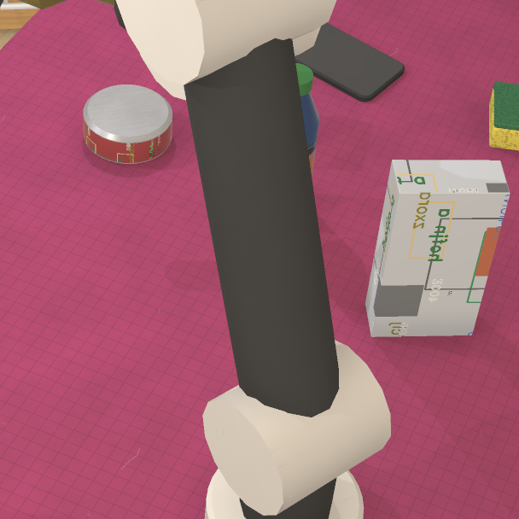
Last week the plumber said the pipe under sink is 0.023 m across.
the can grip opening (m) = 0.08
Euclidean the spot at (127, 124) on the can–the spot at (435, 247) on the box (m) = 0.36
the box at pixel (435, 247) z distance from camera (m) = 1.23
